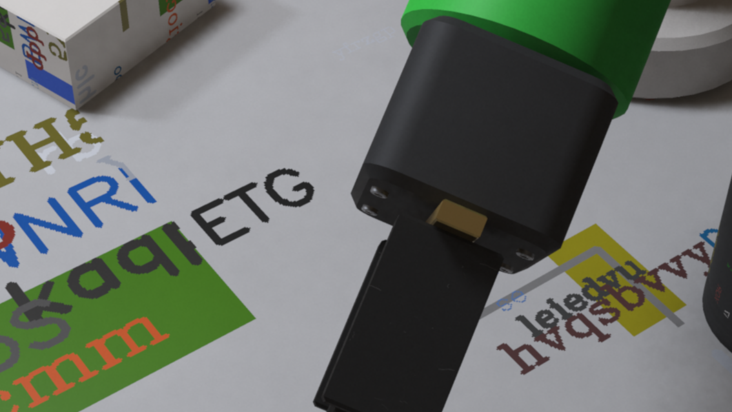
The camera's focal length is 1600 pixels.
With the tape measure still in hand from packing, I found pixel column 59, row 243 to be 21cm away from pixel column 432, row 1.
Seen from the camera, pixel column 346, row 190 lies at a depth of 53cm.
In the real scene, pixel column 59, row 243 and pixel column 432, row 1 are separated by 21cm, point to point.
